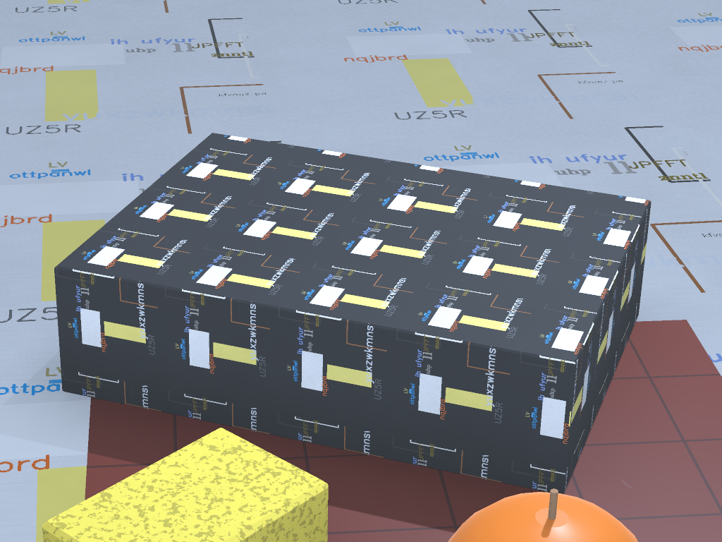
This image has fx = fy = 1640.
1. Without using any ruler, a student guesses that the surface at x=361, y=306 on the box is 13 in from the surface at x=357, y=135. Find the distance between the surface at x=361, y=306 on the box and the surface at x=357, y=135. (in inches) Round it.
14
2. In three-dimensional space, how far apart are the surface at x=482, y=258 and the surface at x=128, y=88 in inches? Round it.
17
